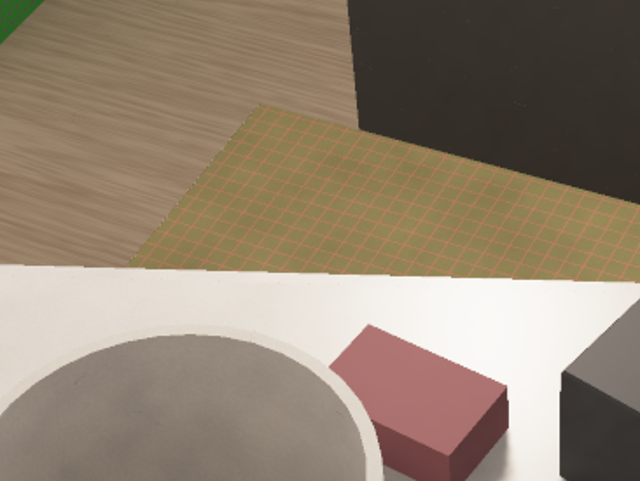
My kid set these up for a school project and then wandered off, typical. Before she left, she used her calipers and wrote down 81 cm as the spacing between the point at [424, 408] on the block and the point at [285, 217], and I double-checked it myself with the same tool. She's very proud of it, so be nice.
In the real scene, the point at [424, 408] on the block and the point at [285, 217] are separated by 81 cm, point to point.
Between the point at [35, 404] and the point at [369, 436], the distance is 7 cm.
